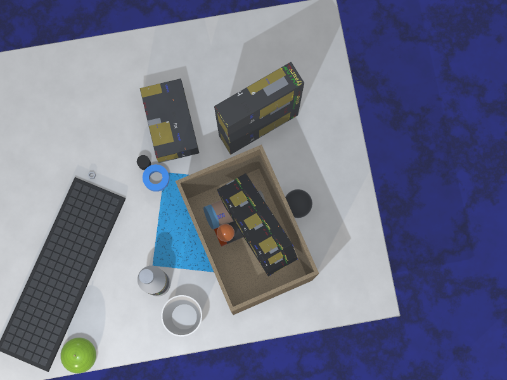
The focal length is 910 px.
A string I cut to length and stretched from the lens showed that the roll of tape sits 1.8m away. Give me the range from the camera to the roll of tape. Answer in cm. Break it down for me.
Depth = 180.0 cm, as given
So the depth is 180.0 cm.
